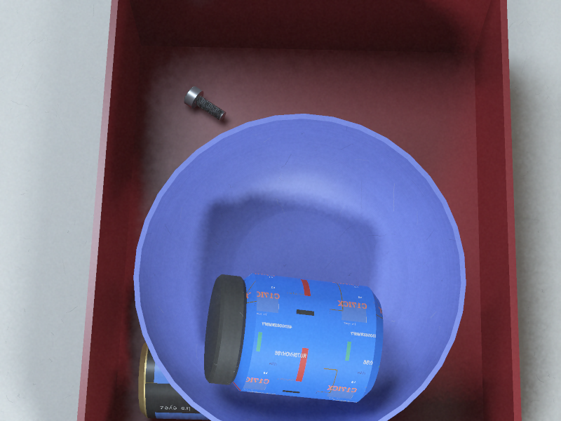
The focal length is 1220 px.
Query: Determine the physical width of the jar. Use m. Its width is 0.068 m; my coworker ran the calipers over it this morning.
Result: 0.068
